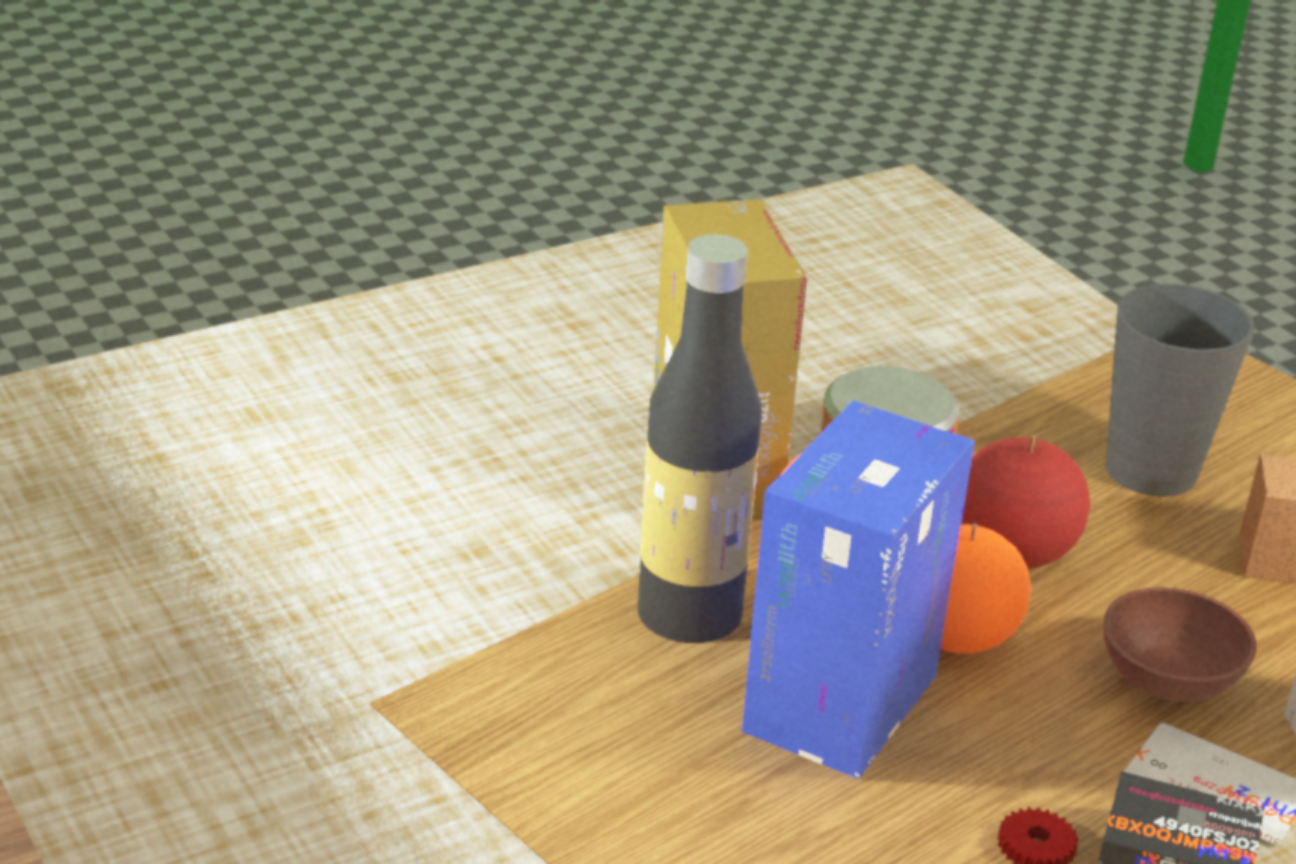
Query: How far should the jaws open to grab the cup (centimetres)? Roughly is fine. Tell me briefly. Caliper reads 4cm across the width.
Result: 4cm
